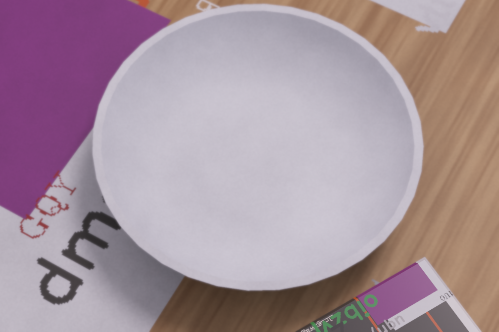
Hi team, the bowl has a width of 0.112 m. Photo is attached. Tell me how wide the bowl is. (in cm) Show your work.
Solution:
Physical size = 11.2 cm (from the question)
Answer: 11.2 cm
